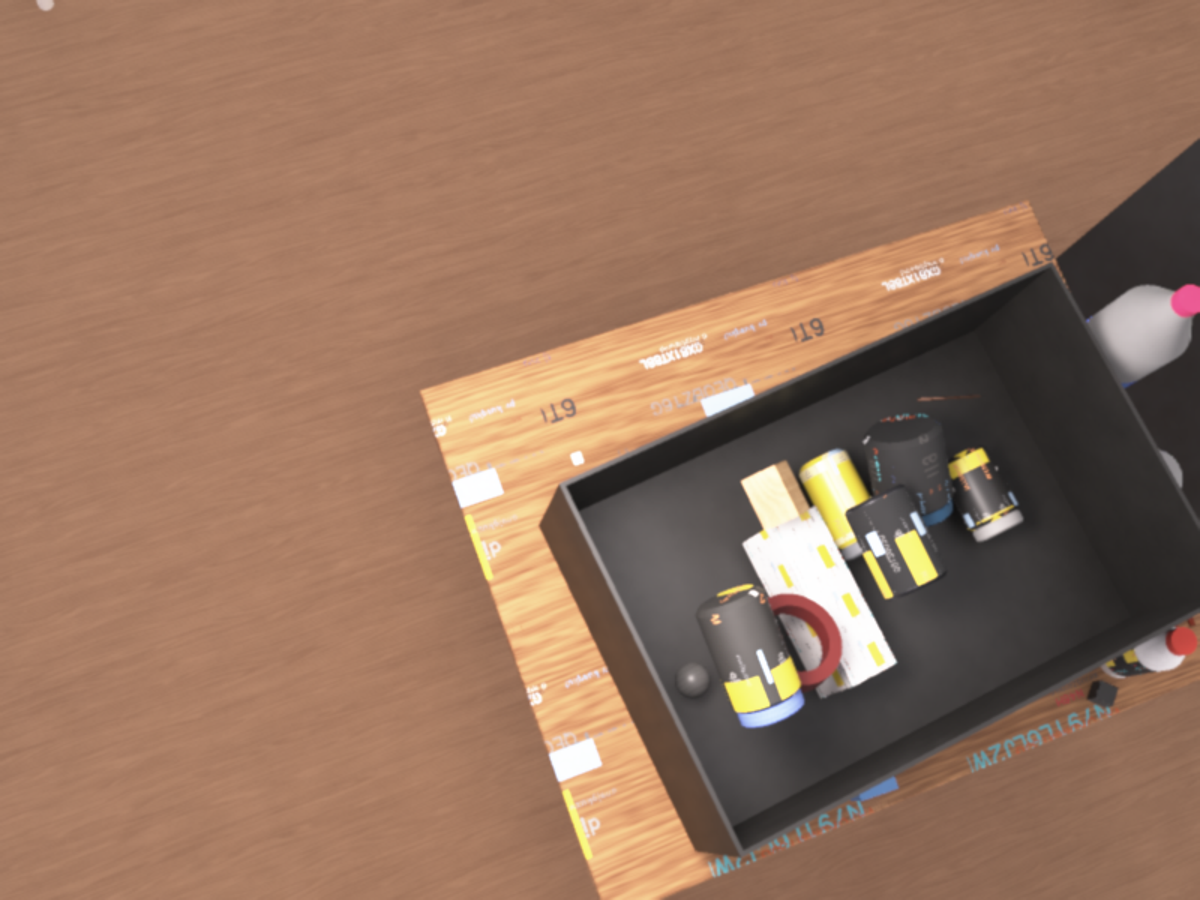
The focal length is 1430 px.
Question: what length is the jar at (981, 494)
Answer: I make the jar at (981, 494) about 0.3 feet.

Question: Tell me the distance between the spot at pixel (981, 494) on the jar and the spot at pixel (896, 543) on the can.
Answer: Around 0.6 feet, point to point.

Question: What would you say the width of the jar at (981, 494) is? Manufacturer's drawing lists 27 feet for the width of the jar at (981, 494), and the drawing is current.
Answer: I think there's been a mix-up: it looks like 0.2 feet, not 27 feet.

